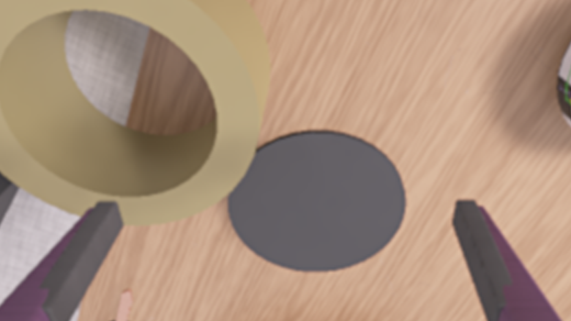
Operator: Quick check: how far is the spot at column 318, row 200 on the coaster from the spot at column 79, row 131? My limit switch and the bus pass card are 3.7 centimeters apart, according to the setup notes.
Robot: about 11.9 centimeters
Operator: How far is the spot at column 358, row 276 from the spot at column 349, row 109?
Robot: about 11.6 centimeters
